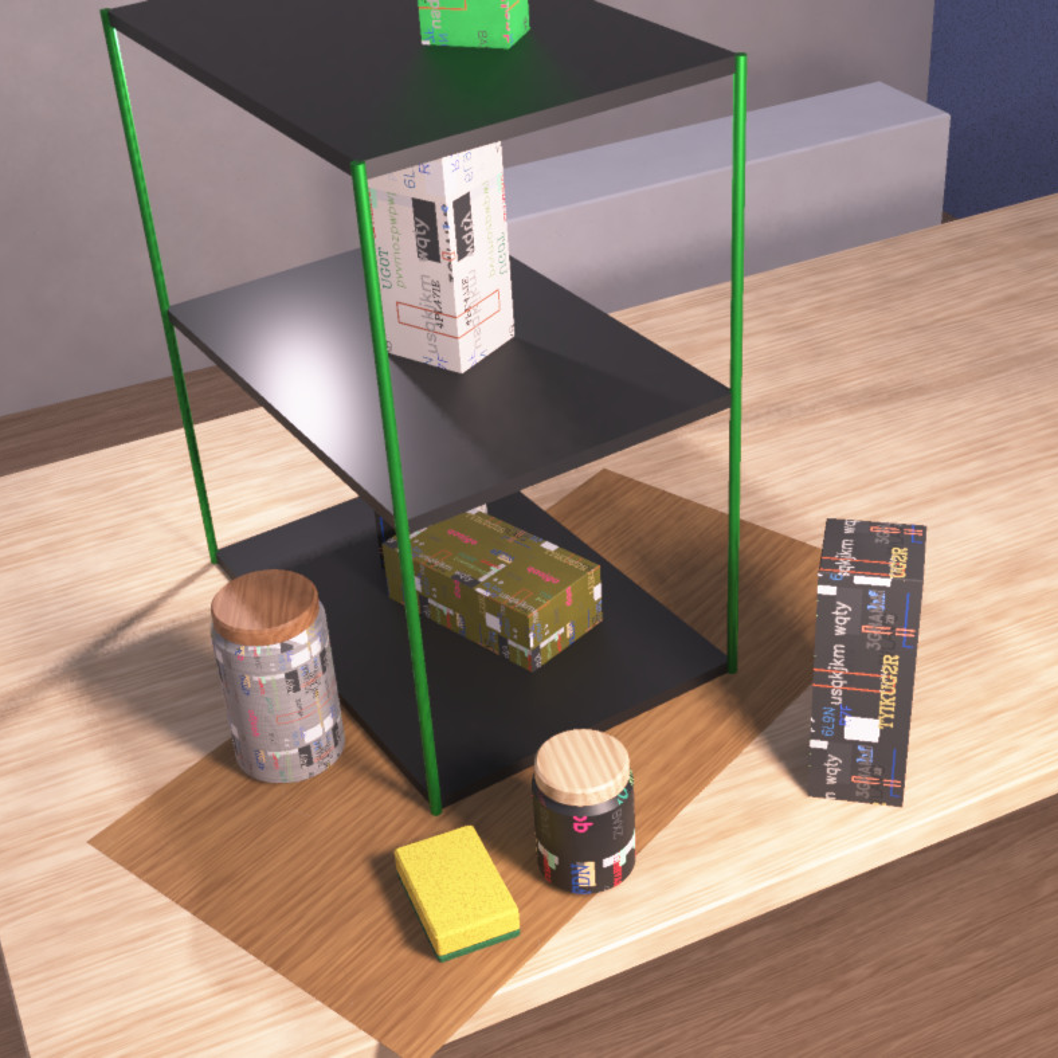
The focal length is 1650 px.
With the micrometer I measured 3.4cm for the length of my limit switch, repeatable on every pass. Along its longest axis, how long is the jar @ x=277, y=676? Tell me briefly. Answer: About 16.1cm.
